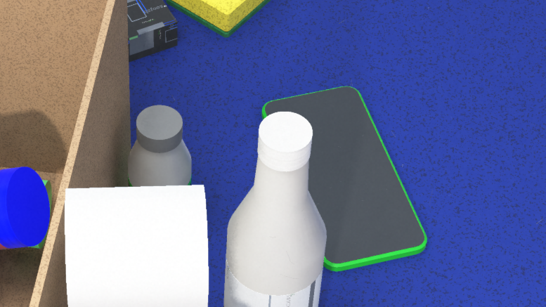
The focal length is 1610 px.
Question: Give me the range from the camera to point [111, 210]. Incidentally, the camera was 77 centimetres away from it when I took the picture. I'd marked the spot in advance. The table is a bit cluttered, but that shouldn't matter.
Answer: 77 centimetres.

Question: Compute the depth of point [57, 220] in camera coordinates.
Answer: Approximately 94 centimetres.

